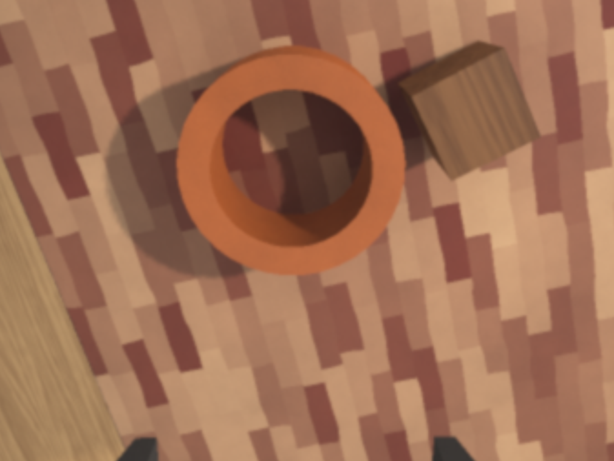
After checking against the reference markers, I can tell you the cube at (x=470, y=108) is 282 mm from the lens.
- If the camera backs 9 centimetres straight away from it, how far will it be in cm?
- Going by the figure you gave, it's 37.2 centimetres.
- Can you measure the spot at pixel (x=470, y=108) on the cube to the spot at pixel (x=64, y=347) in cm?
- The straight-line distance between the spot at pixel (x=470, y=108) on the cube and the spot at pixel (x=64, y=347) is 120.8 centimetres.
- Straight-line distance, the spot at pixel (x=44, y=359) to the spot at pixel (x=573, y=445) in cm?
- The spot at pixel (x=44, y=359) and the spot at pixel (x=573, y=445) are 116.6 centimetres apart.
